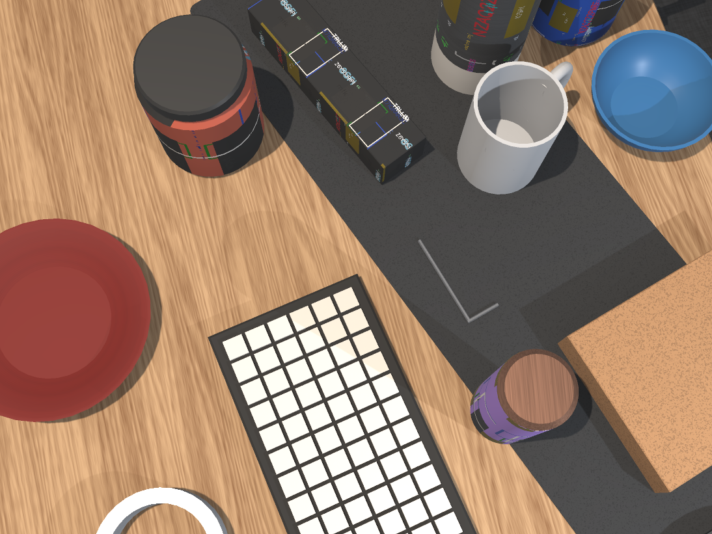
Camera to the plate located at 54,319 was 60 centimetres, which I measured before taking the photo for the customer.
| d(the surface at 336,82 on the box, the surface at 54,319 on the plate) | 26 centimetres. |
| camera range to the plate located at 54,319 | 60 centimetres. |
